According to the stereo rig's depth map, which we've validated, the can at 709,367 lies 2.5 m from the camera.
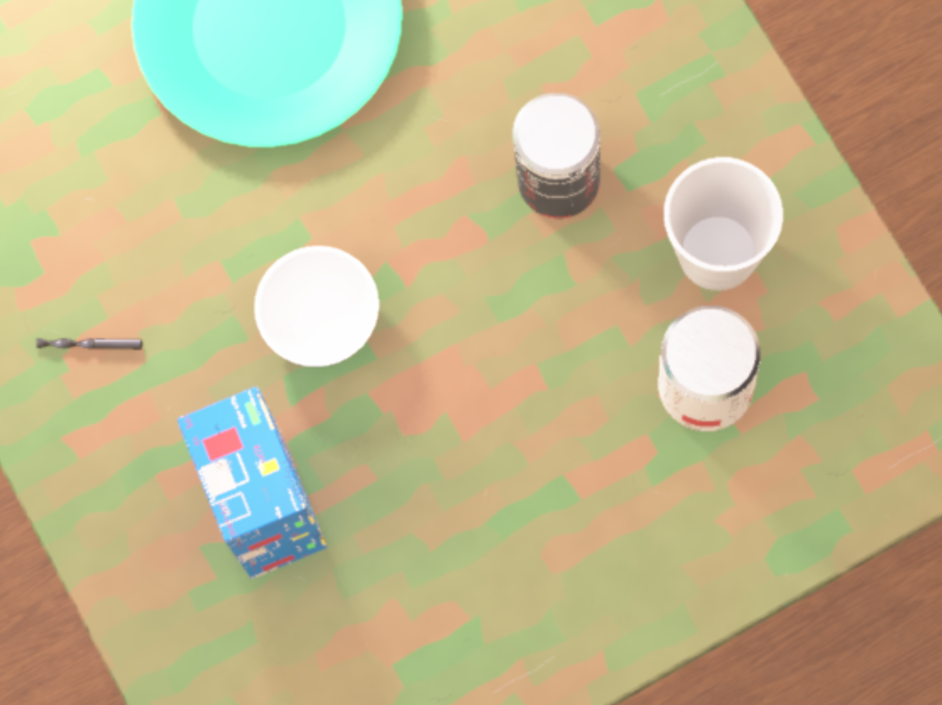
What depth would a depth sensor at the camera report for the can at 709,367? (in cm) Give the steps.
Depth = 250.0 cm (from the question)
There's nothing to calculate: the depth is 250.0 cm.
